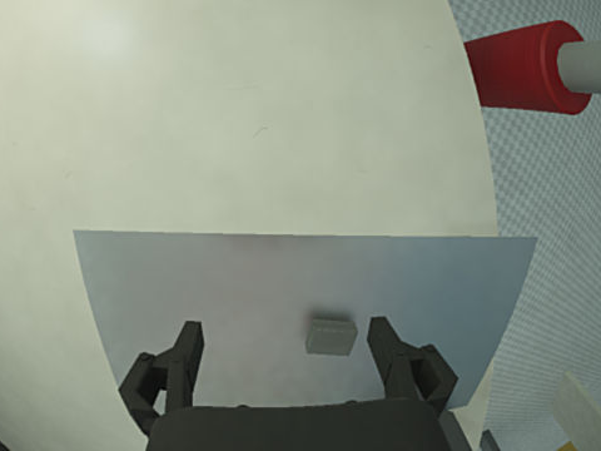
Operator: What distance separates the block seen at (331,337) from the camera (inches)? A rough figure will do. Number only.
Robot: 10
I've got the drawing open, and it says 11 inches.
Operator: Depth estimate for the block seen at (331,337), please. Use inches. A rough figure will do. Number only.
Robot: 11
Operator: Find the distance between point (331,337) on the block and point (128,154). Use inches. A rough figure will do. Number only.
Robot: 9
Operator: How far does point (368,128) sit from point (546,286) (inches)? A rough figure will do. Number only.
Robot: 78
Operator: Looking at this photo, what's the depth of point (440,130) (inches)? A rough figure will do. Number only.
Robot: 10
